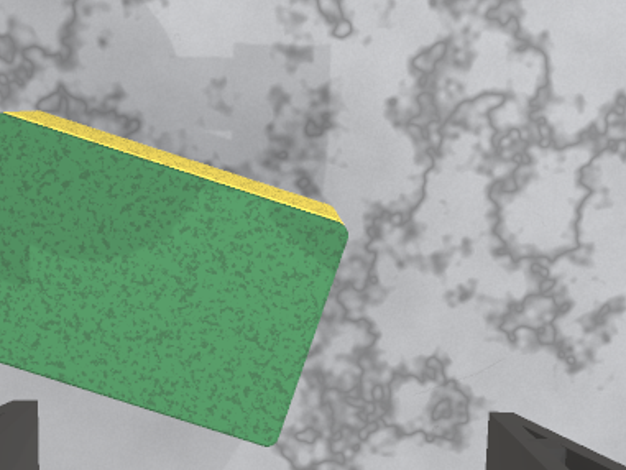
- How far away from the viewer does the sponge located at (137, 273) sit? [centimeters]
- About 19 cm
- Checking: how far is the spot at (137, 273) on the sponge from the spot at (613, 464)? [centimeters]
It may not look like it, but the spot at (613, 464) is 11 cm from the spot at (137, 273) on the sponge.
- 11 cm
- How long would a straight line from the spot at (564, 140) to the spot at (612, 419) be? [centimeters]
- About 8 cm
